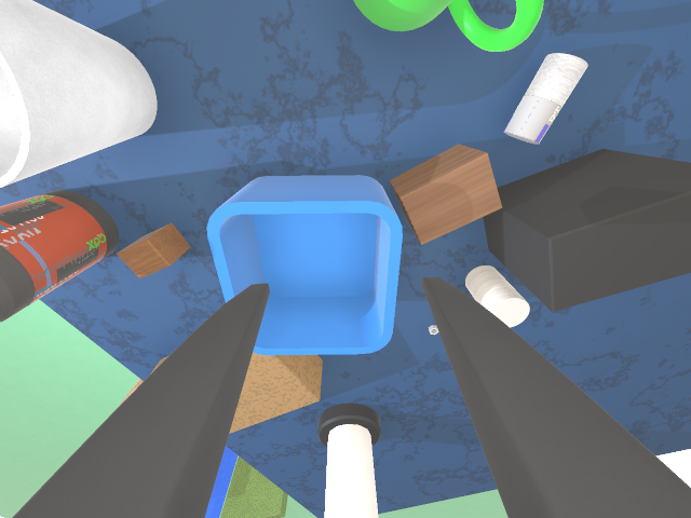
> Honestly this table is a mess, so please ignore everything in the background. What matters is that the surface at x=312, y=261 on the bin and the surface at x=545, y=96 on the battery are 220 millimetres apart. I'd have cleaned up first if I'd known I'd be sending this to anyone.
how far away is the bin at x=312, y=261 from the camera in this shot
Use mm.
271 millimetres
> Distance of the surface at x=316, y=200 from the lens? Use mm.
171 millimetres
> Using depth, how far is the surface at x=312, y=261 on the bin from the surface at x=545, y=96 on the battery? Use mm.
220 millimetres
